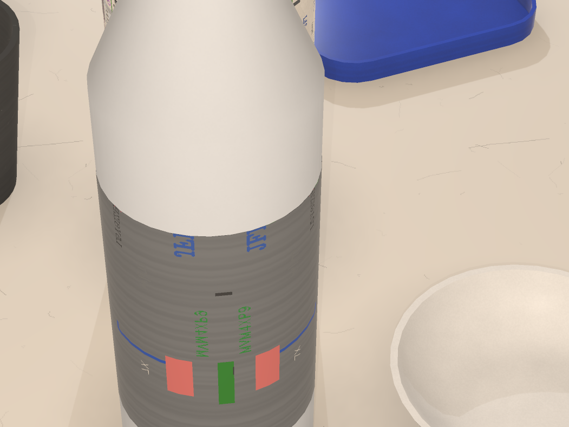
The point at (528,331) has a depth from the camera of 63.5 cm.
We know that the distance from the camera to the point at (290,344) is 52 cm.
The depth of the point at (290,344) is 52 cm.
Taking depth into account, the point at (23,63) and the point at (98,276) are 17 cm apart.
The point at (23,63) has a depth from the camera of 78.5 cm.
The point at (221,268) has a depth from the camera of 47.8 cm.
